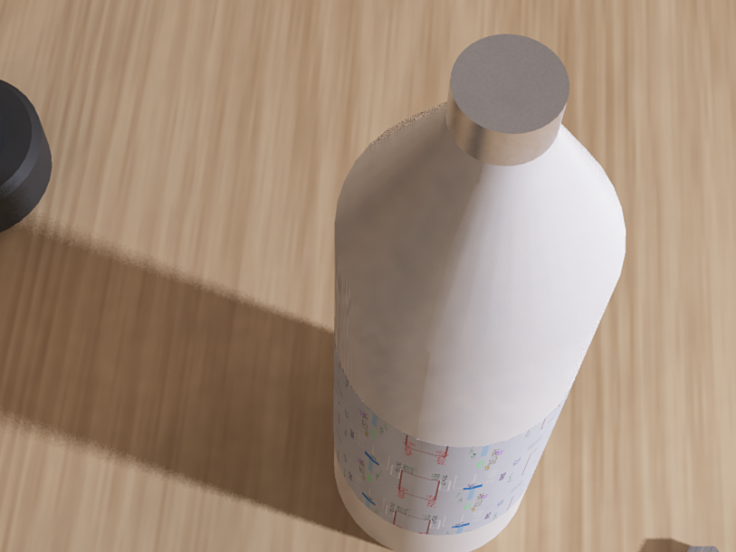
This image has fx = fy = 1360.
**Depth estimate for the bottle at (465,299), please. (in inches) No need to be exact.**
15 inches.

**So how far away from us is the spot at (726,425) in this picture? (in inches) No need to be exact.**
25 inches.

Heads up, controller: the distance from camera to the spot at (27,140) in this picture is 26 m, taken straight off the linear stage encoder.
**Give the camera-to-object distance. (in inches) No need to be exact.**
That 26 m doesn't fit this picture. I'd estimate 26 inches.

